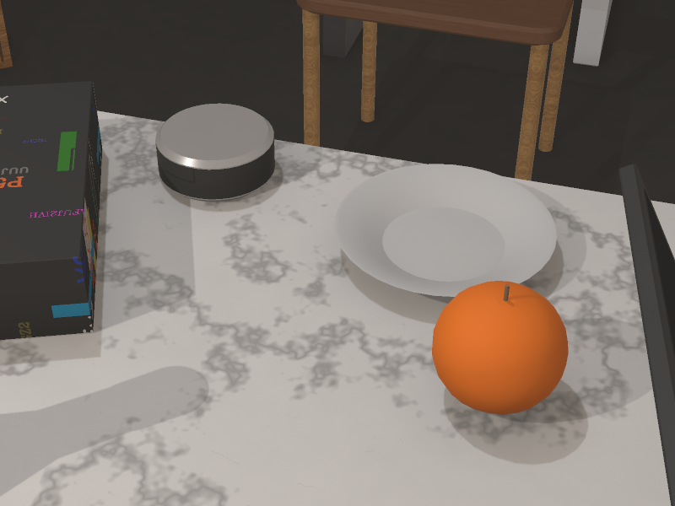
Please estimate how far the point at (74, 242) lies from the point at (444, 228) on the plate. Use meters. About 0.252 m.
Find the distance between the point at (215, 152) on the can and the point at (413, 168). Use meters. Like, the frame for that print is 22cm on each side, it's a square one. About 0.14 m.
